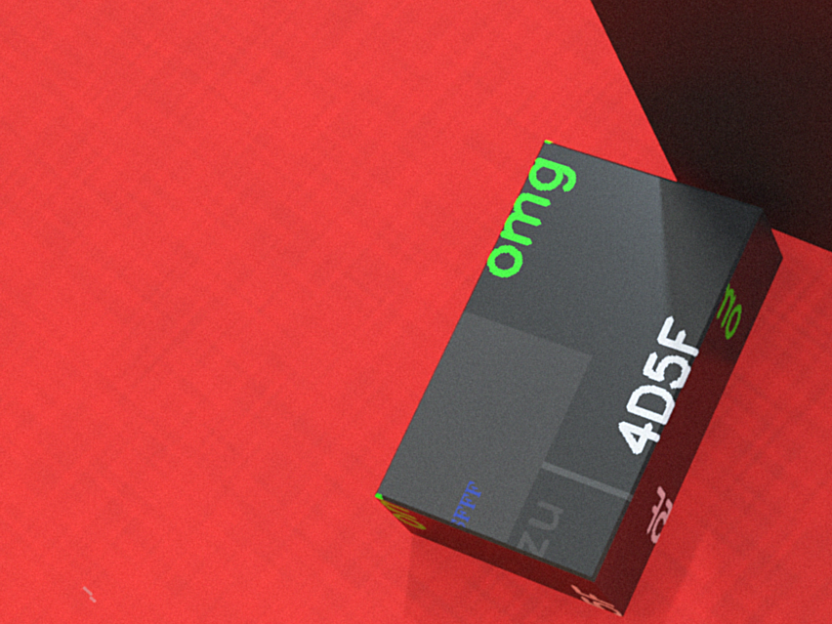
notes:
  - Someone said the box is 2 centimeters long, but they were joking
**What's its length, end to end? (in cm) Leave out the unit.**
9.8

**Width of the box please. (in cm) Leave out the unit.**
6.3

